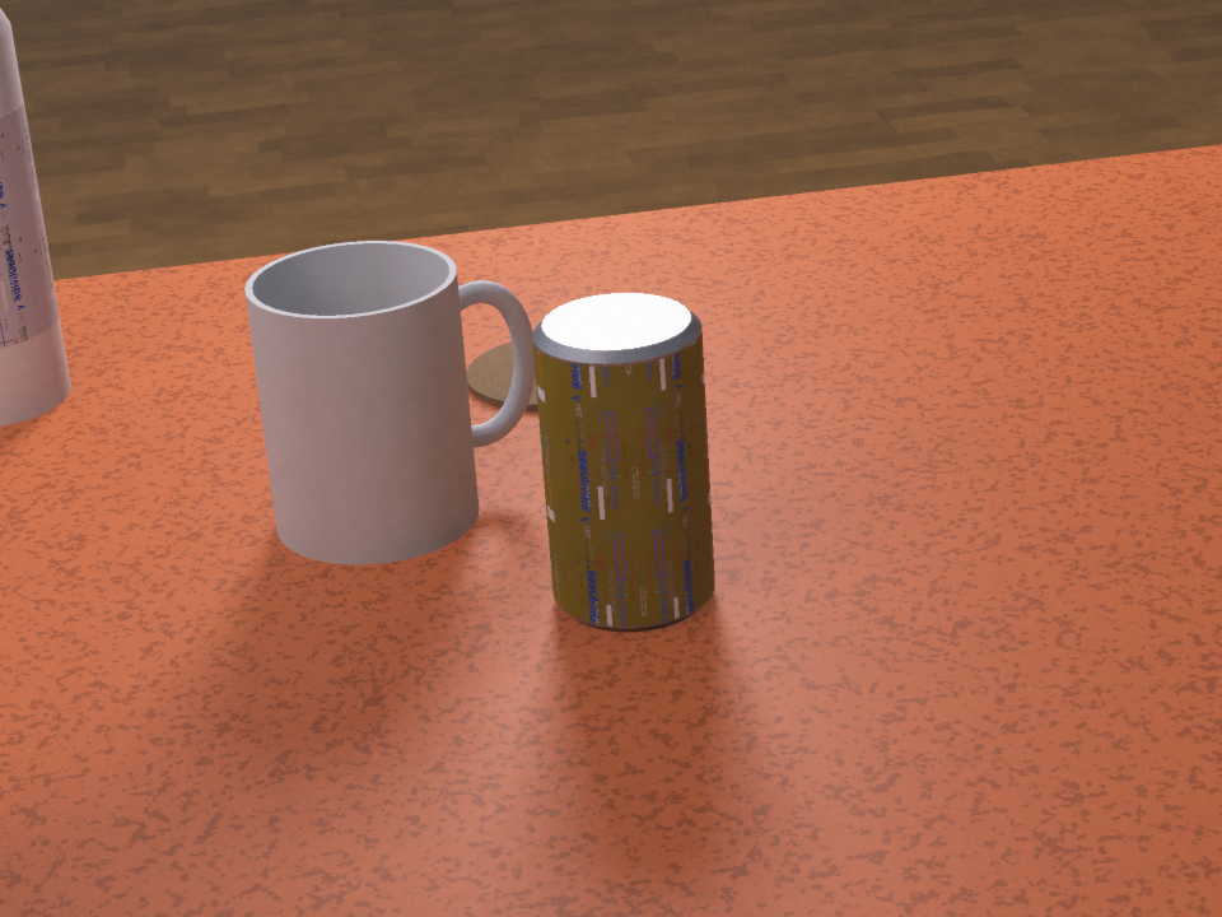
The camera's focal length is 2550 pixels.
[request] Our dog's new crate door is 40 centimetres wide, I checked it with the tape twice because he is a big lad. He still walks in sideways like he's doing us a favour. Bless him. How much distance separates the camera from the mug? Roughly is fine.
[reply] It's roughly 105 centimetres from the lens.
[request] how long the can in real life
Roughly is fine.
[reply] It's about 13 centimetres long.
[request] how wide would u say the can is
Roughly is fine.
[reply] Probably around 6 centimetres.
